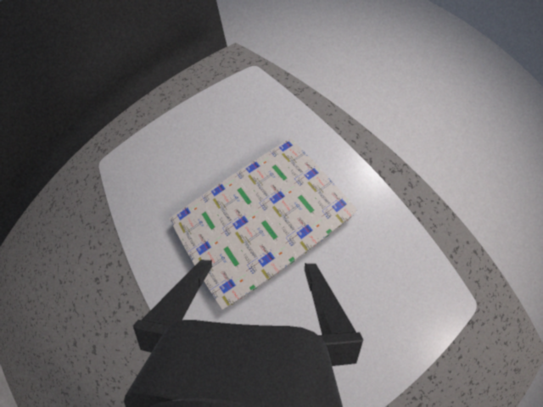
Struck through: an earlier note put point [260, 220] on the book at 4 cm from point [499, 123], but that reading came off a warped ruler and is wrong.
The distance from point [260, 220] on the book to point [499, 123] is 236 cm.
